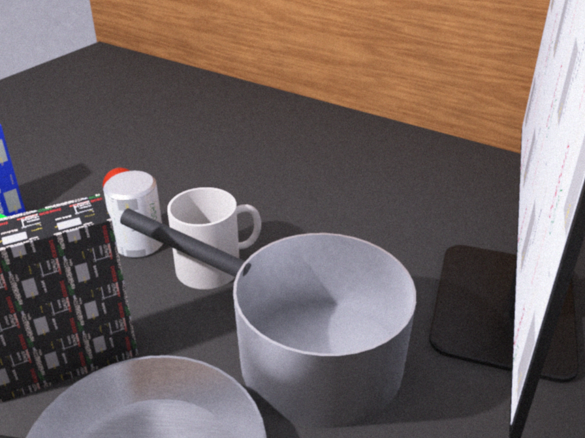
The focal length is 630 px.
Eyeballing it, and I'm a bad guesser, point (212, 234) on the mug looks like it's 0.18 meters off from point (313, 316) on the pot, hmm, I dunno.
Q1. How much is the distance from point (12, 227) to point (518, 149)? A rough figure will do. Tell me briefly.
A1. Somewhere around 0.89 meters.

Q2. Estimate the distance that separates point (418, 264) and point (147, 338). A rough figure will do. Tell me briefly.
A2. I get 0.39 meters.

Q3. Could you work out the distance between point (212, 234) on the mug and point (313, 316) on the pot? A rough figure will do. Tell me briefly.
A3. Around 0.17 meters.

